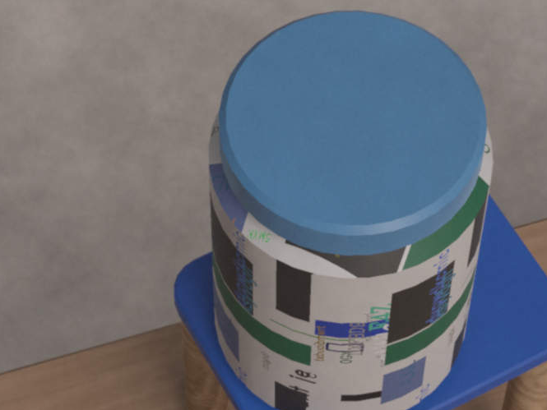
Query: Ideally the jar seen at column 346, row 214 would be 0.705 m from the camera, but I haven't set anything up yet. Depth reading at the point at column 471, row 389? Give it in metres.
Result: approximately 0.711 m
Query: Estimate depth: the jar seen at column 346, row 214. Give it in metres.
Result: approximately 0.602 m
